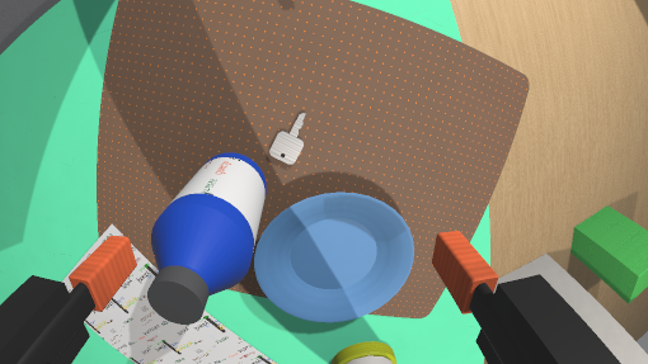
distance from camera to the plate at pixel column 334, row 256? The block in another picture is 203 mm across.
316 mm

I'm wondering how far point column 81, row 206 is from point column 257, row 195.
226 mm

